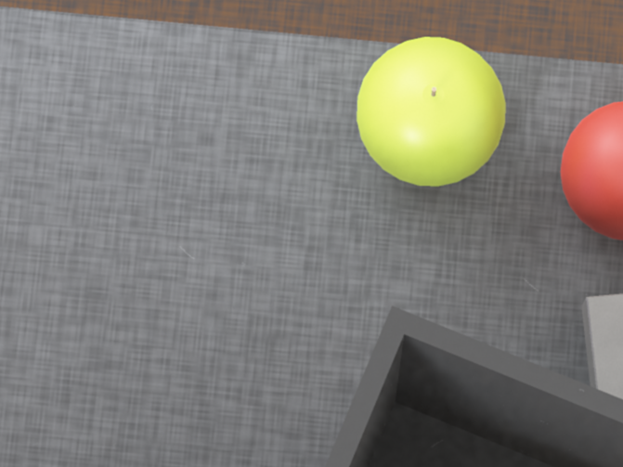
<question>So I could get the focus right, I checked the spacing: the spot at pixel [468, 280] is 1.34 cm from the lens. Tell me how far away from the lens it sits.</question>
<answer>1.34 cm can't be right. It looks like about 1.34 metres.</answer>
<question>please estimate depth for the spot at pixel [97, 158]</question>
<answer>1.36 metres.</answer>
